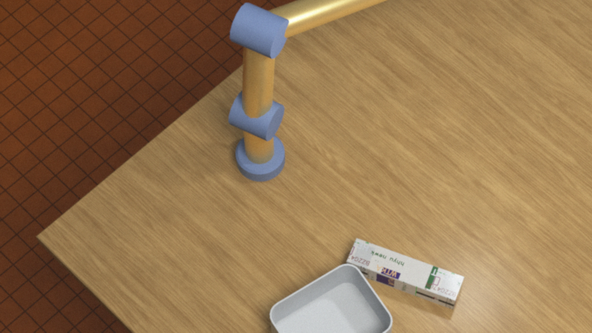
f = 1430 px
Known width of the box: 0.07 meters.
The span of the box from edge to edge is 0.07 meters.
